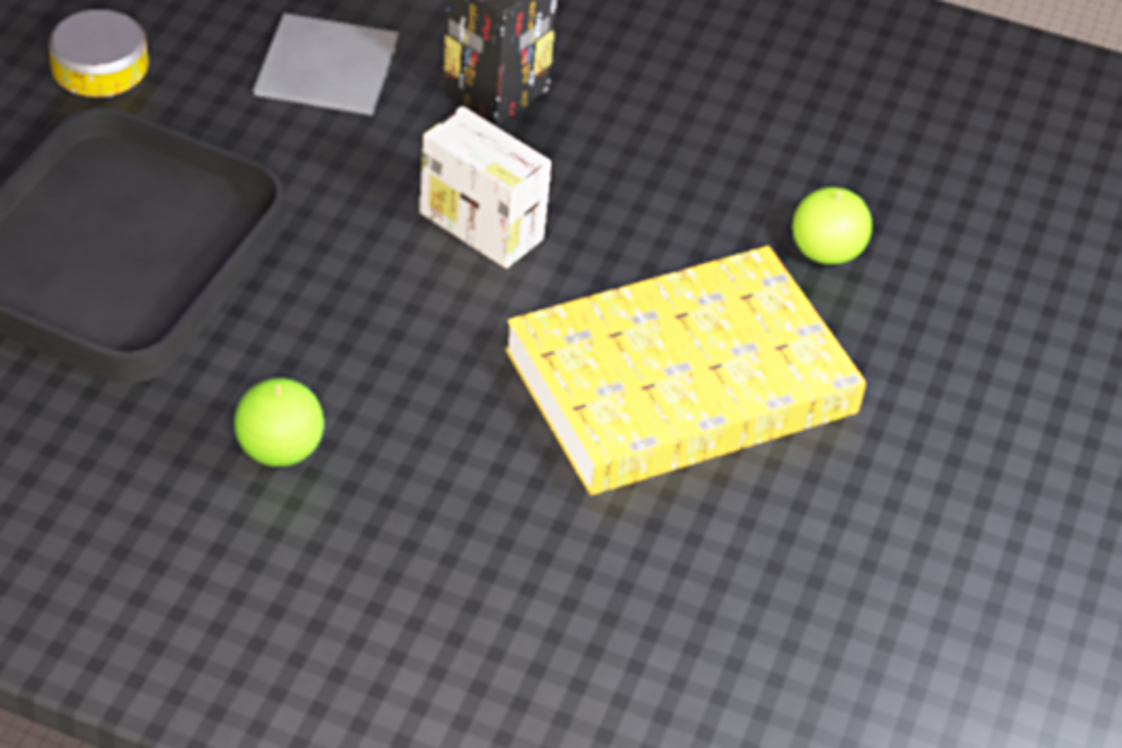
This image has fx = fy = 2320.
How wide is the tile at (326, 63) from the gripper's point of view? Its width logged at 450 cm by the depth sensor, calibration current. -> Roughly 11 cm. The 450 cm figure must have the wrong number or unit.
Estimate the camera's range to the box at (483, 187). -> 189 cm.
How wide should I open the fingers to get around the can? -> 8 cm.
